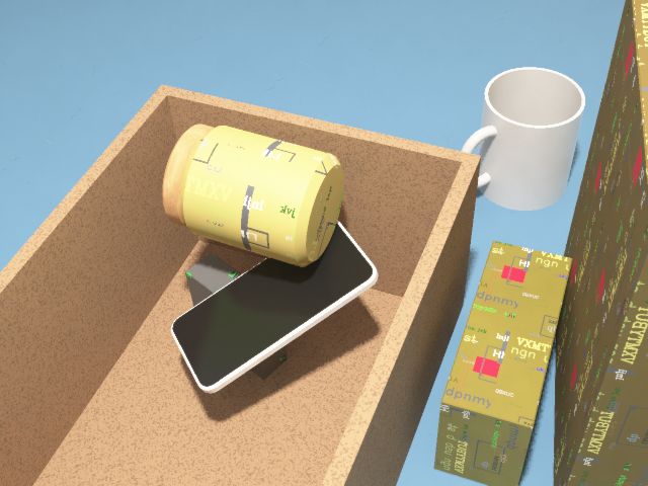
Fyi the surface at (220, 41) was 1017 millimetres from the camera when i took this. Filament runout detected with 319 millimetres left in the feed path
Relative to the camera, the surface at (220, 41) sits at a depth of 1017 millimetres.
